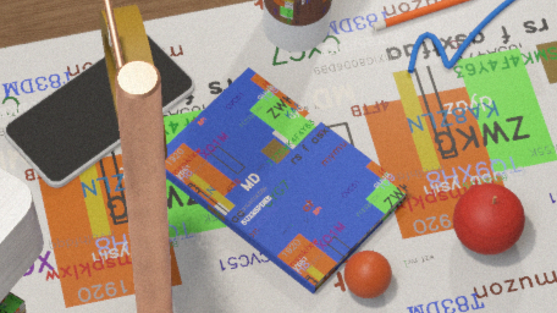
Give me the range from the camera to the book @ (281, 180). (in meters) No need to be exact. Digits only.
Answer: 1.5
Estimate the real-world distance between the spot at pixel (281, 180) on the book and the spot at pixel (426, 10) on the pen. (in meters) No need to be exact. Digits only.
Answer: 0.2
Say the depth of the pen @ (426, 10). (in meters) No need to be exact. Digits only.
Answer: 1.6
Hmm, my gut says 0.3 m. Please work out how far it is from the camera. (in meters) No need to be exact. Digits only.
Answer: 1.6
